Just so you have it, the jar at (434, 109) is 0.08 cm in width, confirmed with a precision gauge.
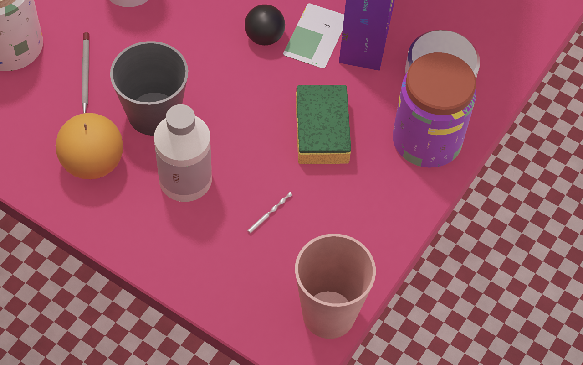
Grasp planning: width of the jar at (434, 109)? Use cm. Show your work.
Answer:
0.08 cm can't be right, so I'll go by the picture.
Depth ≈ 131.4 cm
Opposite edges: (399, 99), (469, 120)
Span in the image = √((469 − 399)² + (120 − 99)²) = 73 px
Focal length ≈ 1210 px
Actual span = depth × span in the image / focal length = 131.4 × 73 / 1210 = 7.9 cm
